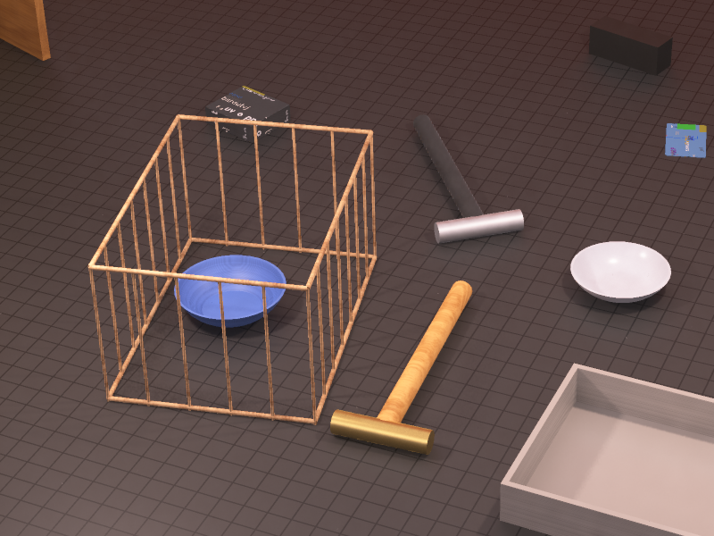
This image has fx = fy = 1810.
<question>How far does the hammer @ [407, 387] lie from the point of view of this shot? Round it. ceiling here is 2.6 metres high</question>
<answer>2 metres</answer>
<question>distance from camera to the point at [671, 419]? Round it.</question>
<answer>2 metres</answer>
